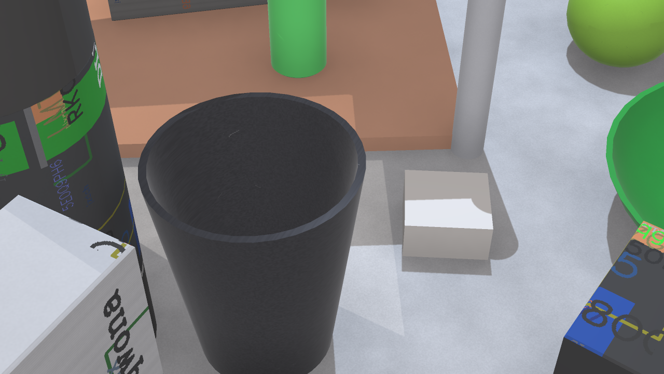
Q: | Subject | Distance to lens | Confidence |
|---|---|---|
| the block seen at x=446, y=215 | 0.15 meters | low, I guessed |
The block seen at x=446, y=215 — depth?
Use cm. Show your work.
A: True size ≈ 4.2 cm
Edges: (402, 213), (491, 216)
Size in the image = √((491 − 402)² + (216 − 213)²) = 89 px
Focal length ≈ 880 px
Distance = focal length × true size ÷ size in the image = 880 × 4.2 ÷ 89 = 41.5 cm
